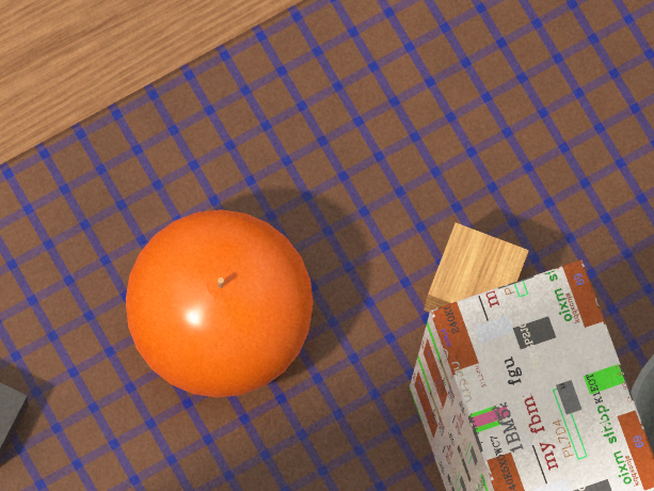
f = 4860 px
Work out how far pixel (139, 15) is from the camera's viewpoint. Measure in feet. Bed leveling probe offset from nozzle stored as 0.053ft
10.1ft

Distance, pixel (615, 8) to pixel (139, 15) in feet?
3.3ft

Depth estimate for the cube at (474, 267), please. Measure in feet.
6.8ft

